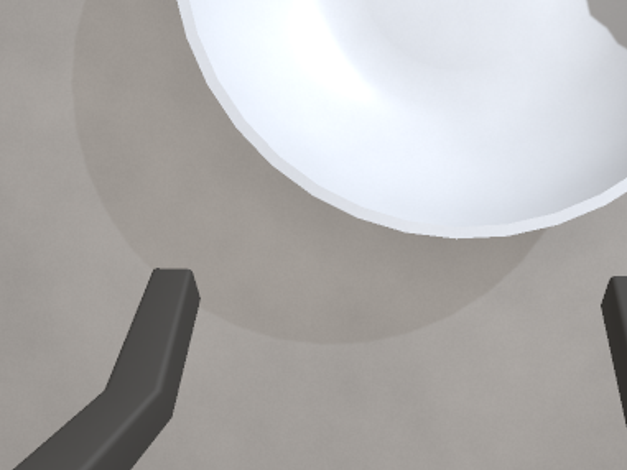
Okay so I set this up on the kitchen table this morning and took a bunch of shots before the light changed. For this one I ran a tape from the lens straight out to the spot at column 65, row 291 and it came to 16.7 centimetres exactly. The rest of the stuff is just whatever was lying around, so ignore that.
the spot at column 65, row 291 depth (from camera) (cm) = 16.7
